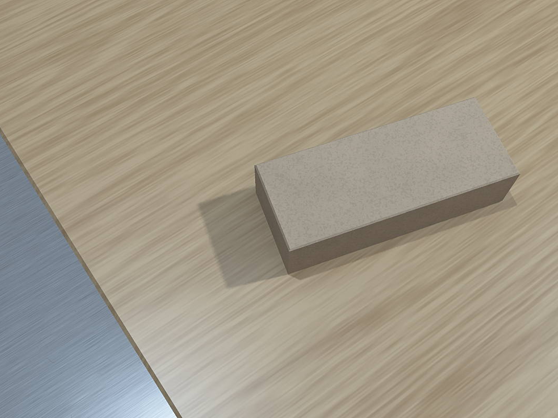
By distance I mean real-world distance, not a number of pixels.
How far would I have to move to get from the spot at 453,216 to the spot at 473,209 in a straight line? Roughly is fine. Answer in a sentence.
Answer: It comes to 0.01 m.
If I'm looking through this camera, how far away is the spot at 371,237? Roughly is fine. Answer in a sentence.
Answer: It's 0.33 m away.
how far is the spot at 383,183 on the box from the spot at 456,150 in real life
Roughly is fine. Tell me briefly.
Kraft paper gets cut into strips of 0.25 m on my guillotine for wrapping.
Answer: Approximately 0.04 m.
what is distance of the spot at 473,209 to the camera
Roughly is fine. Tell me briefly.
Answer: 0.35 m.
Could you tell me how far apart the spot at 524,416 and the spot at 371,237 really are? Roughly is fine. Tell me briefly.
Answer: ~0.11 m
